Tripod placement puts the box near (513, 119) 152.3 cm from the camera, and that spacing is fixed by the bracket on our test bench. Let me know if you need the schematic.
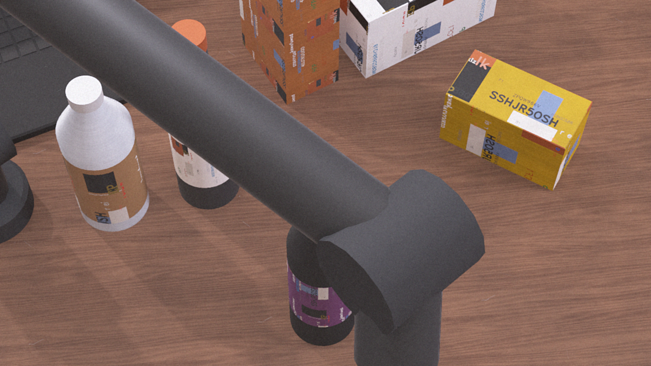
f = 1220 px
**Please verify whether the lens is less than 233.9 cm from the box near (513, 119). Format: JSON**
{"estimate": true}

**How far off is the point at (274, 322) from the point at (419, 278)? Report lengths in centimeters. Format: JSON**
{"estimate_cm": 63}

